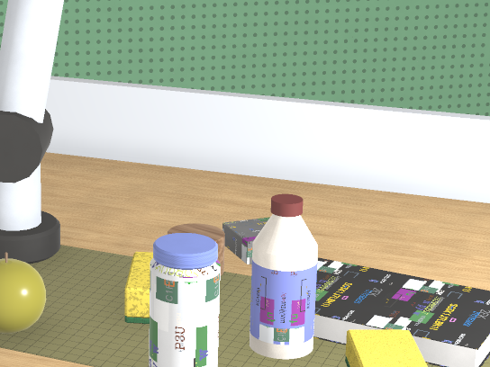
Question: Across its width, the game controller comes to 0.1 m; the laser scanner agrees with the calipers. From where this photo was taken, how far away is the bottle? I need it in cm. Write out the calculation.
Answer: Real size ≈ 6.1 cm
Edges: (251, 275), (316, 277)
Size in the image = √((316 − 251)² + (277 − 275)²) = 65 px
Focal length ≈ 1370 px
Distance = focal length × real size ÷ size in the image = 1370 × 6.1 ÷ 65 = 128.6 cm
